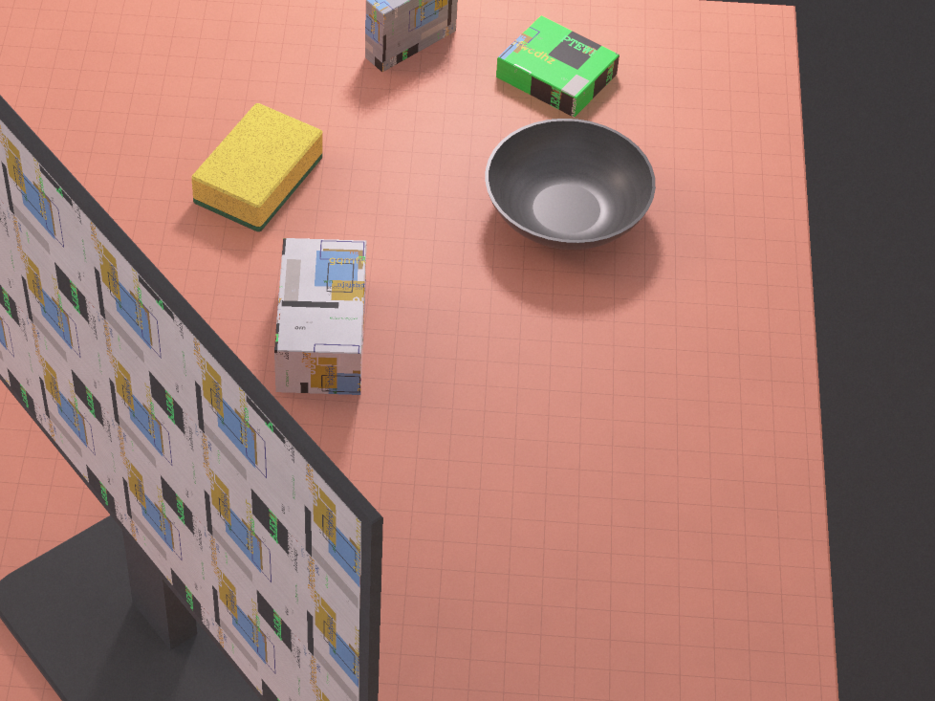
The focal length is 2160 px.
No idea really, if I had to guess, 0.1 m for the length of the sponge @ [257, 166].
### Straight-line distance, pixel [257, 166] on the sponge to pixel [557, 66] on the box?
Measured point to point, pixel [257, 166] on the sponge and pixel [557, 66] on the box are 0.32 m apart.

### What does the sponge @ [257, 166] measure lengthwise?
Along its longest axis, the sponge @ [257, 166] measures 0.12 m.

